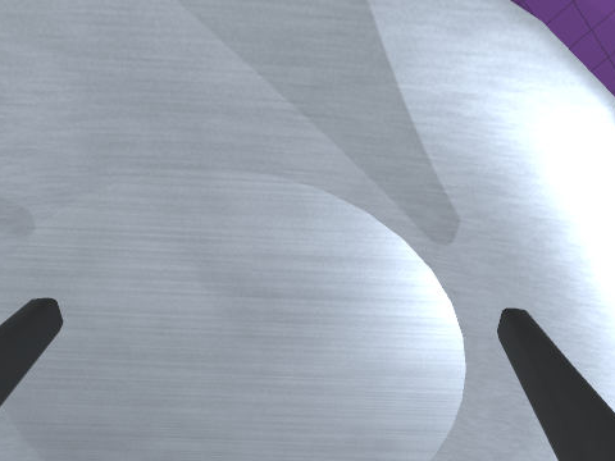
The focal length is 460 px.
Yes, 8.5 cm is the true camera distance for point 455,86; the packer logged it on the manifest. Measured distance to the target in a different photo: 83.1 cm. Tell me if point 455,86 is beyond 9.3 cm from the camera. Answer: no
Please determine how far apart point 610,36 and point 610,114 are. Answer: It comes to 2.3 cm.
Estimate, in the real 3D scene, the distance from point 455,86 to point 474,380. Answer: 8.4 cm
